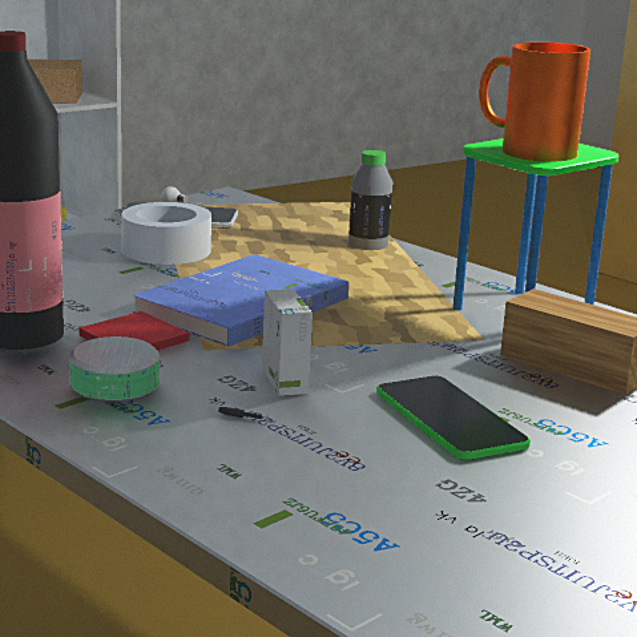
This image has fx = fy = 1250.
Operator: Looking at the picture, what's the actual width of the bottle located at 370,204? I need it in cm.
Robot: roughly 4.9 centimetres
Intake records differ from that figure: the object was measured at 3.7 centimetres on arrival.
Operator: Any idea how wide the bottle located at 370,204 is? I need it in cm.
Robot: 3.7 centimetres wide.
